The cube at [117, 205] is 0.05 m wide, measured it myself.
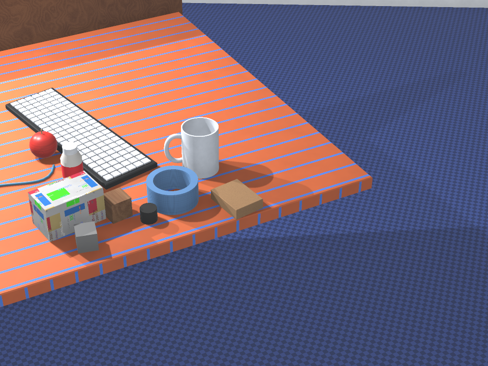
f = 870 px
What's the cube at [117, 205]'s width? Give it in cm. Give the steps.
Real size = 5.0 cm (given)
No estimate is needed, so the answer is 5.0 cm.
